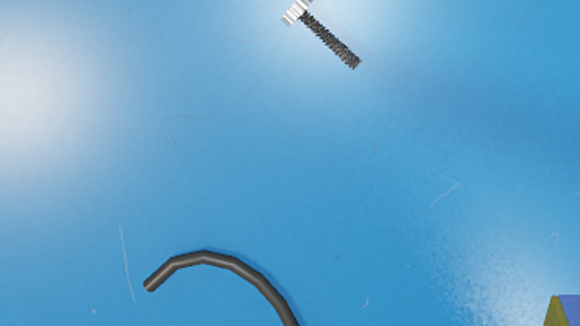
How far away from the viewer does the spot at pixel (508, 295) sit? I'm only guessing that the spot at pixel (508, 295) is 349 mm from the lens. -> 288 mm
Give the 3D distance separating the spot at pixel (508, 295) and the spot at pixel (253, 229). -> 116 mm
